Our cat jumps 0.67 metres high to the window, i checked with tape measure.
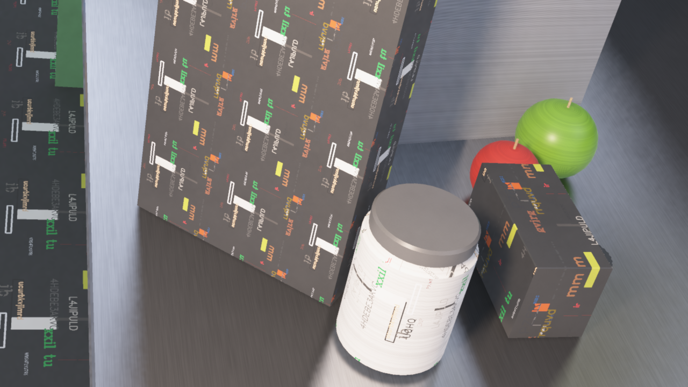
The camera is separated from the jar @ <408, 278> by 0.73 metres.
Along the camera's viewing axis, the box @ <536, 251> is 0.81 metres out.
